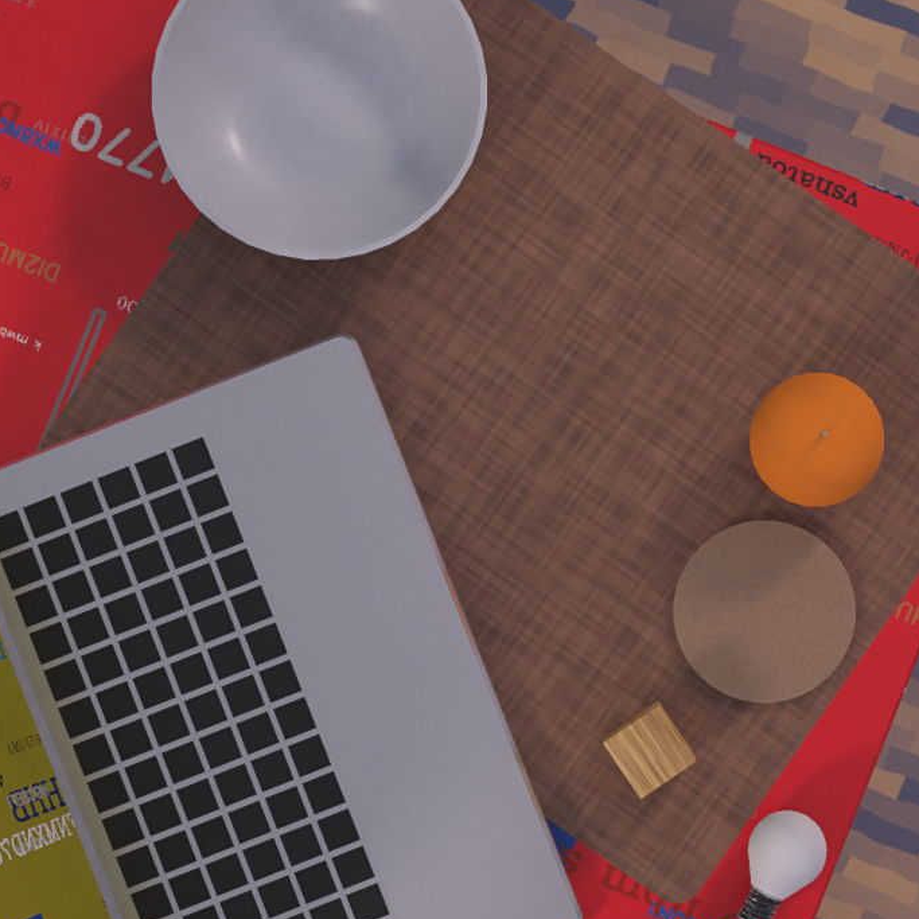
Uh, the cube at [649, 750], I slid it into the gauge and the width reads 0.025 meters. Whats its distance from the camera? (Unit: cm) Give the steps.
Physical size: about 2.5 cm (given)
Edge pixels: (621, 768), (677, 731)
Apparent size = sqrt((677 - 621)^2 + (768 - 731)^2) = 67 px
Focal length: about 1800 px
Distance = focal length * physical size / apparent size = 1800 * 2.5 / 67 = 67.2 cm
